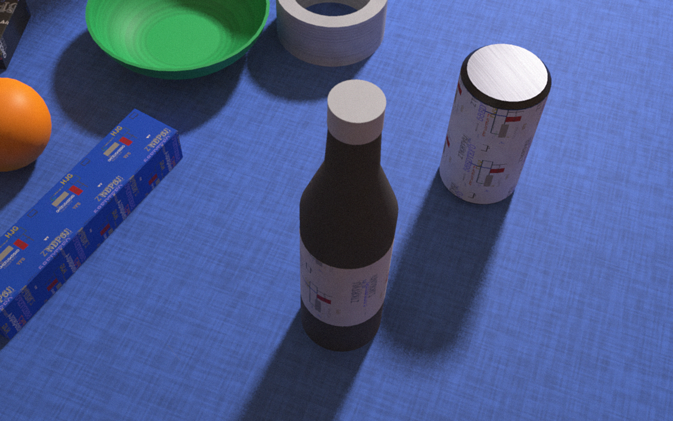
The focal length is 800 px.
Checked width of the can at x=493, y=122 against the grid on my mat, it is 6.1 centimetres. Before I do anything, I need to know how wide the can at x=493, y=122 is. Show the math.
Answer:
Physical span = 6.1 cm, as given
So the width is 6.1 cm.
